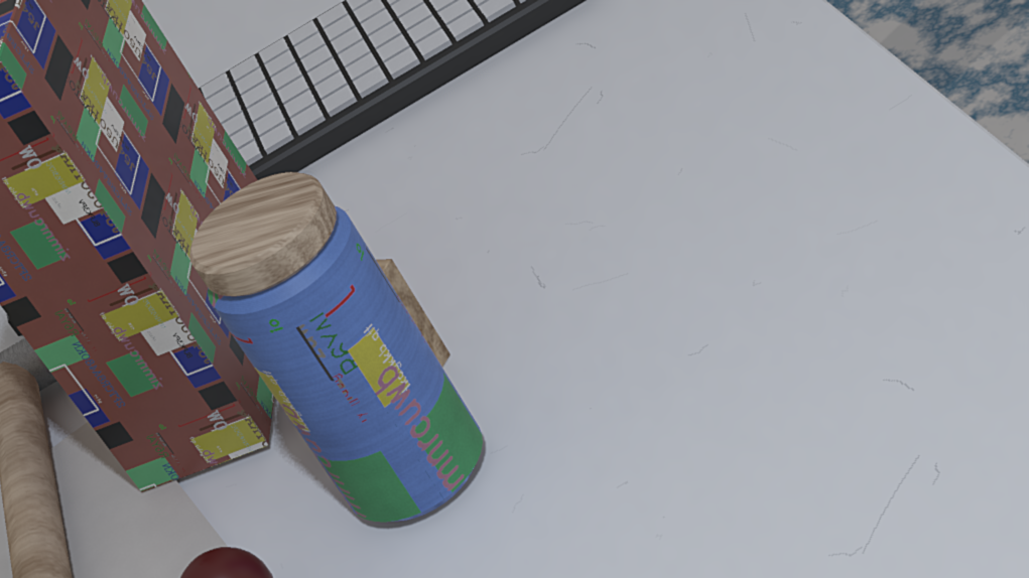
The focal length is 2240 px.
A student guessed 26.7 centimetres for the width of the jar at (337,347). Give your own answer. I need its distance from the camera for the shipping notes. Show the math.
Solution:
True size ≈ 6.0 cm
Edges: (273, 393), (402, 305)
Size in pixels = √((402 - 273)² + (393 - 305)²) = 156 px
Depth = focal length · true size / size in pixels = 2240 · 6.0 / 156 = 86.2 cm
